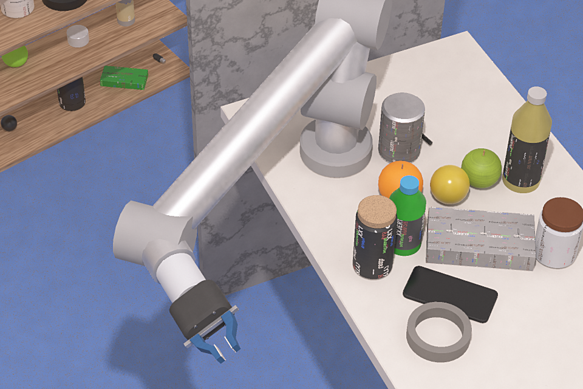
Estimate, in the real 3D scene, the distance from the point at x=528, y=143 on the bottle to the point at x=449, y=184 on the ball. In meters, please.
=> 0.15
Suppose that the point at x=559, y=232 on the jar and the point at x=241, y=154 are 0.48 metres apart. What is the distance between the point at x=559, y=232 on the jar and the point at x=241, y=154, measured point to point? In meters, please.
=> 0.48
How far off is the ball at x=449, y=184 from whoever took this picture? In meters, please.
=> 2.22
